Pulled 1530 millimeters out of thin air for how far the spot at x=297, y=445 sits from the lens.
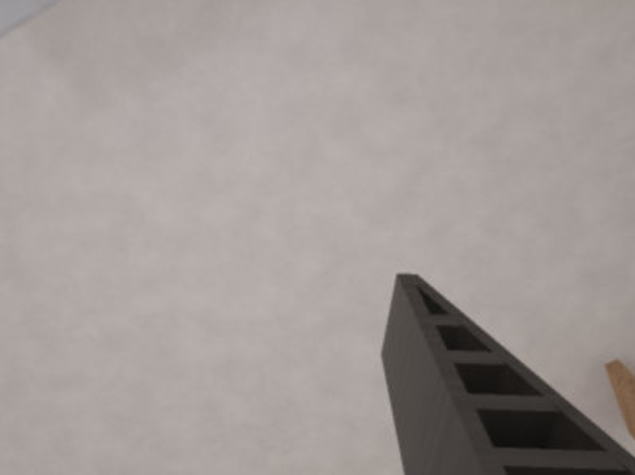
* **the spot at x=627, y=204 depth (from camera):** 1344 millimeters
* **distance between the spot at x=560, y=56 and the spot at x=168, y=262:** 810 millimeters
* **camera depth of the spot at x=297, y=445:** 1480 millimeters
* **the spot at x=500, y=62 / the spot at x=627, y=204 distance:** 420 millimeters
